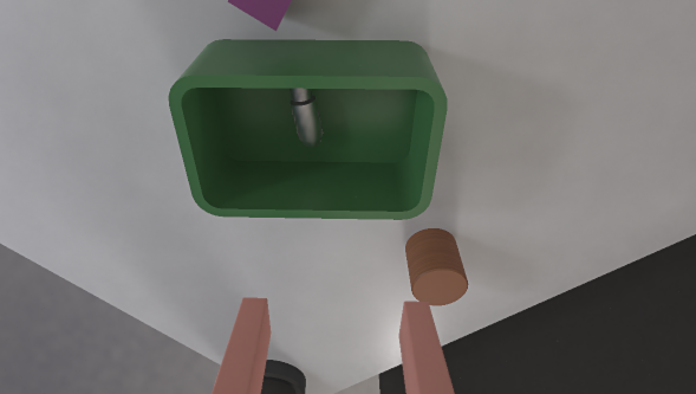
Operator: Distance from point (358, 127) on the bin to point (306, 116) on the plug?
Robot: The distance is about 0.044 m.
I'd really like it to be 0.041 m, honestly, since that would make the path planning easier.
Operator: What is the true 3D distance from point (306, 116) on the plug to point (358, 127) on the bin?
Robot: About 0.044 m.
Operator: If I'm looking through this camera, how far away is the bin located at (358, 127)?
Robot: I'd say 0.313 m.
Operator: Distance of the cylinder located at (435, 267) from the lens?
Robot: 0.338 m.
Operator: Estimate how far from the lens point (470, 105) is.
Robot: Point (470, 105) sits about 0.307 m away.
